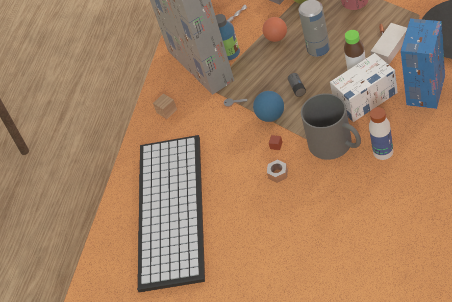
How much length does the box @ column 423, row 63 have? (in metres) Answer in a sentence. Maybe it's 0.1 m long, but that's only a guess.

It's 0.19 m long.

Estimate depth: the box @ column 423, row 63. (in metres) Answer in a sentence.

The camera is 1.98 m from the box @ column 423, row 63.

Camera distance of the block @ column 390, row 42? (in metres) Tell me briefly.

Depth: 2.19 m.

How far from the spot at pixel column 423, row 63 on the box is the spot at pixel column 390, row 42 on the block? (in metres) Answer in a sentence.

The distance is about 0.22 m.

